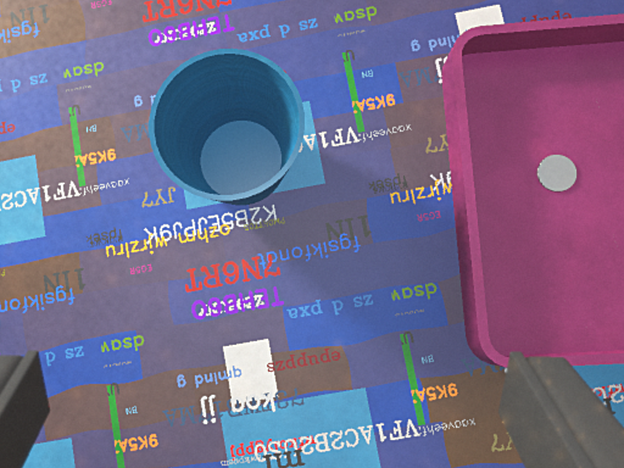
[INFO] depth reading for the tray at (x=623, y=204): 15.9 in
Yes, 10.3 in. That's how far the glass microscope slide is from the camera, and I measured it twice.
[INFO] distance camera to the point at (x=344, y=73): 16.5 in
